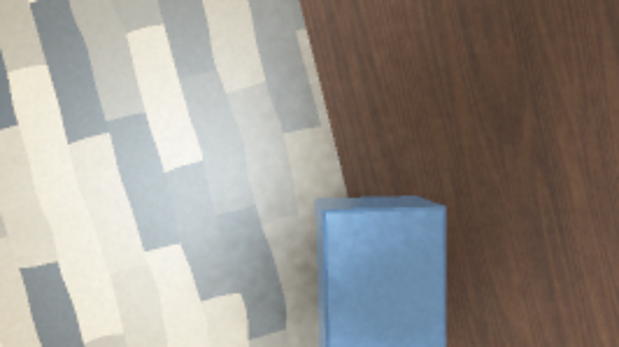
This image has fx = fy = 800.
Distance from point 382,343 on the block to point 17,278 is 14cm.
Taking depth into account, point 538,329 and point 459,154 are 7.3cm apart.
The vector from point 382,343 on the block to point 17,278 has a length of 14cm.
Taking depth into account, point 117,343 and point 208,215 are 5.9cm apart.
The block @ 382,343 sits 24cm from the camera.
